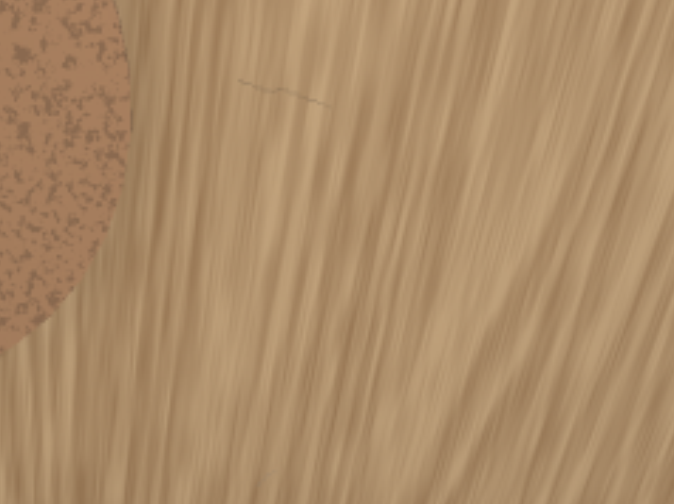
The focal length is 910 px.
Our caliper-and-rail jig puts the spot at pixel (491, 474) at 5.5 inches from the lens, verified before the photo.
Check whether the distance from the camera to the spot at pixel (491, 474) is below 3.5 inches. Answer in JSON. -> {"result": false}
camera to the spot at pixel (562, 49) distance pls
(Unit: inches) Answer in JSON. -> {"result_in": 4.7}
